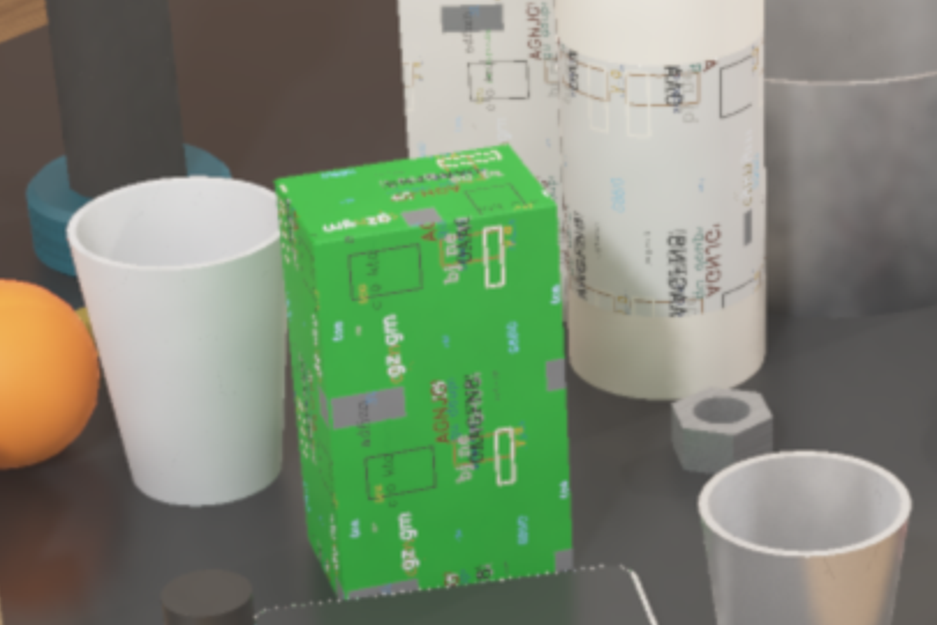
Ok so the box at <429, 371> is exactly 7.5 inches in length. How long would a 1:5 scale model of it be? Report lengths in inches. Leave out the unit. 1.5
